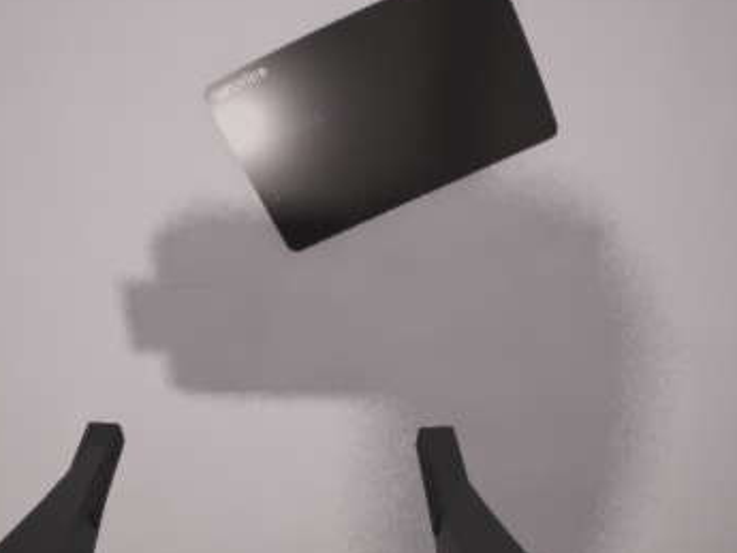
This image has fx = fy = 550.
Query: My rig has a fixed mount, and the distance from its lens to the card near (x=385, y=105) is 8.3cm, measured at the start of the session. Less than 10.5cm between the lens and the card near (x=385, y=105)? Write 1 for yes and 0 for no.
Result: 1
